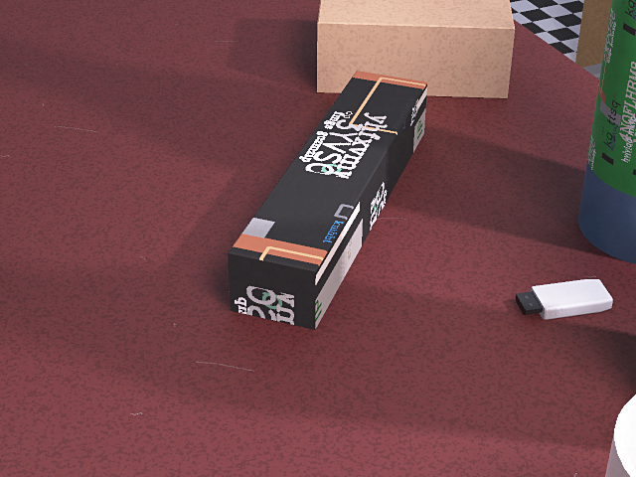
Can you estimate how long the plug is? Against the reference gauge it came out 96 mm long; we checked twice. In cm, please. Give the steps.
True size ~ 9.6 cm (given)
Answer: 9.6 cm
